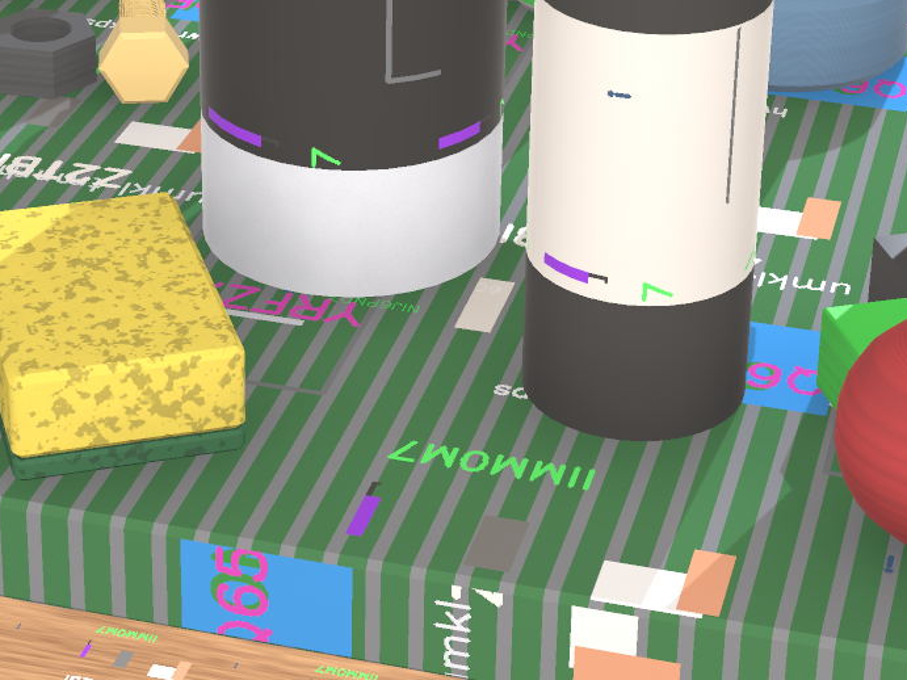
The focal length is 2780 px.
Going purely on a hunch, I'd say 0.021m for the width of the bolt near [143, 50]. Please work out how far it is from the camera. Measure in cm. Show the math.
Real span ≈ 2.7 cm
Edge pixels: (98, 67), (174, 32)
Span in pixels = √((174 − 98)² + (67 − 32)²) = 84 px
Distance from the camera = focal length × real span ÷ span in pixels = 2780 × 2.7 ÷ 84 = 89.4 cm
